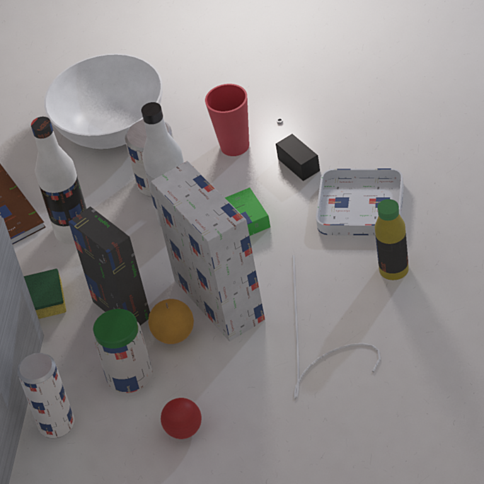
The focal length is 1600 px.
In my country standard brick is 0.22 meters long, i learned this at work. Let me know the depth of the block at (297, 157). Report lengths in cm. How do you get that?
Actual span ≈ 7.6 cm
Edge pixels: (279, 141), (316, 172)
Span in the image = √((316 - 279)² + (172 - 141)²) = 48 px
Depth = focal length × actual span / span in the image = 1600 × 7.6 / 48 = 253.3 cm
